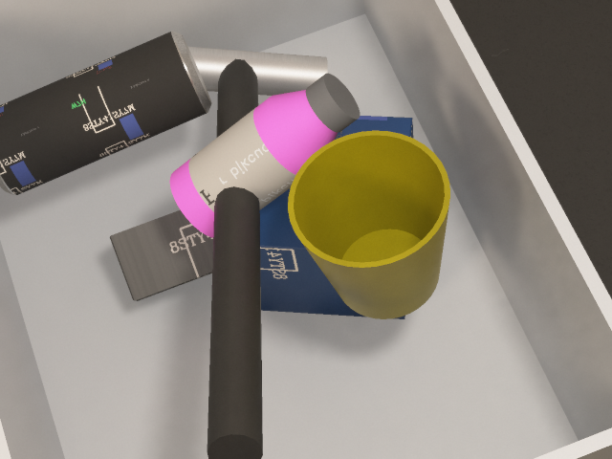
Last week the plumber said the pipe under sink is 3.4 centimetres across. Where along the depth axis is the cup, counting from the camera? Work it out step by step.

Real size ≈ 8.0 cm
Endpoints: (317, 265), (446, 173)
Apparent size = √((446 − 317)² + (265 − 173)²) = 158 px
Focal length ≈ 1370 px
Distance = focal length × real size ÷ apparent size = 1370 × 8.0 ÷ 158 = 69.4 cm
